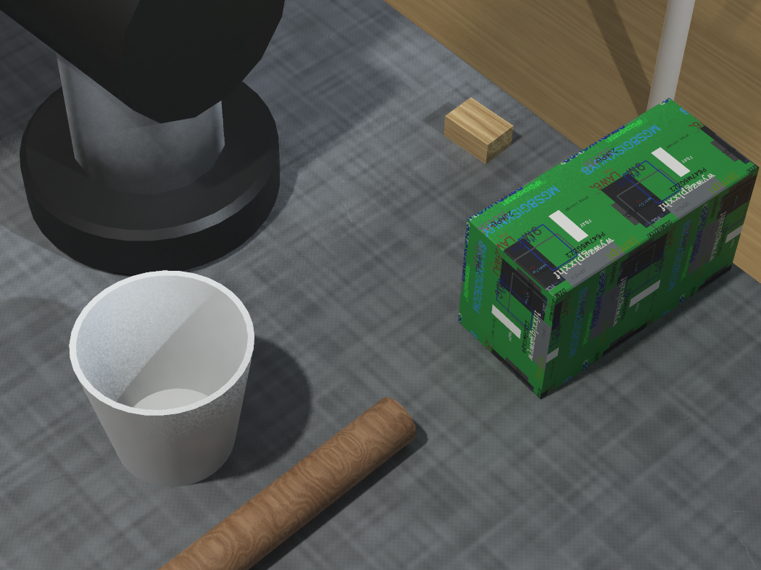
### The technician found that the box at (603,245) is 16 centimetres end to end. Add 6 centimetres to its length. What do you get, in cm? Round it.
22 centimetres.

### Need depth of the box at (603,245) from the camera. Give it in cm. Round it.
About 77 centimetres.

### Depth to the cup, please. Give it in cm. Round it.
About 79 centimetres.

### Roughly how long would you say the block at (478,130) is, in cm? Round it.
About 4 centimetres.

